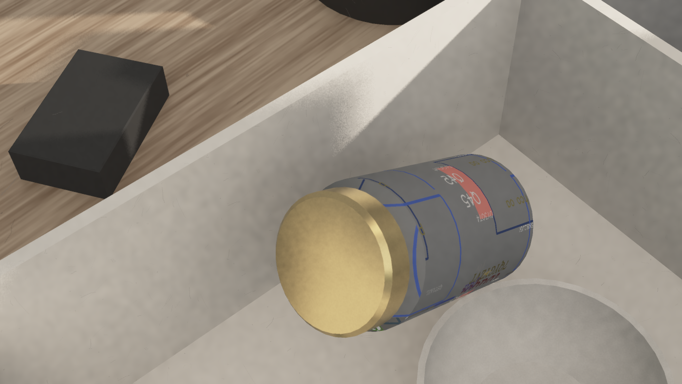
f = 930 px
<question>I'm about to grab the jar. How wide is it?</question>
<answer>5.8 centimeters</answer>
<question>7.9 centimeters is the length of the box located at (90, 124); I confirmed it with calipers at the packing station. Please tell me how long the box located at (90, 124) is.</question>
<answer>7.9 centimeters</answer>
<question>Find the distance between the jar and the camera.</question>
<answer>31.6 centimeters</answer>
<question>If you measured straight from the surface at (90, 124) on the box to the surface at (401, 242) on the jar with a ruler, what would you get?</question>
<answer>21.8 centimeters</answer>
